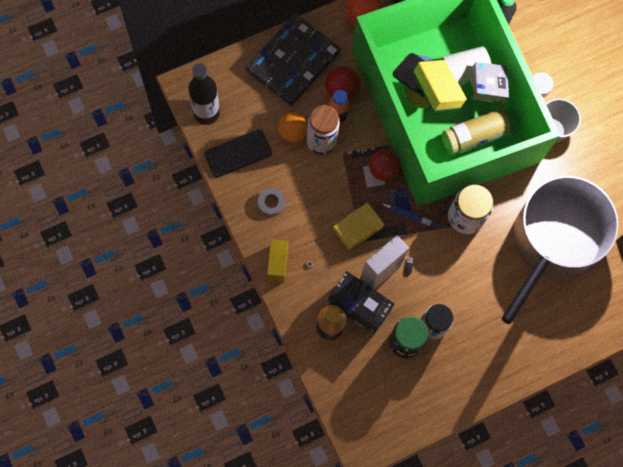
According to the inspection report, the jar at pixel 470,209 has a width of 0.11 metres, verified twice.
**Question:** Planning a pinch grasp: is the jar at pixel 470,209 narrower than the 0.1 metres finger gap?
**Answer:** No.

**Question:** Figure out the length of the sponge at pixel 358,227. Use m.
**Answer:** 0.14 metres.

